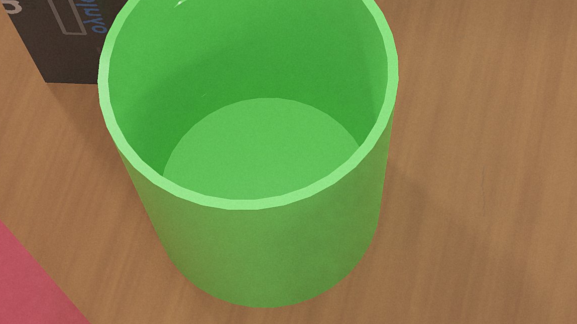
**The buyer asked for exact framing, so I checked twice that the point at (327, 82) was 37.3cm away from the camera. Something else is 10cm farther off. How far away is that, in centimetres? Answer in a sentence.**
It works out to 47.3cm.

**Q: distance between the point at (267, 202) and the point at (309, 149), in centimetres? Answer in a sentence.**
It comes to 11.6cm.

